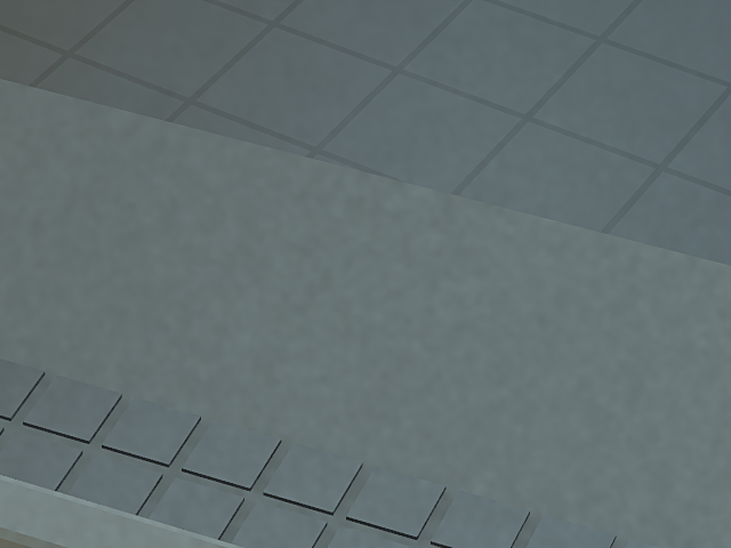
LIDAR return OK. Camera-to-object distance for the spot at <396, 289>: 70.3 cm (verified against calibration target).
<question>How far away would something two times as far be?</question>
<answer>That comes to 140.6 cm.</answer>
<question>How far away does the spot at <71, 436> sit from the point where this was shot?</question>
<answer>Depth: 66.8 cm.</answer>
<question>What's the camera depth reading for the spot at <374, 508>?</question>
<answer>The camera is 65 cm from the spot at <374, 508>.</answer>
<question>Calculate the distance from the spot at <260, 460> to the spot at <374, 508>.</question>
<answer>2.8 cm</answer>
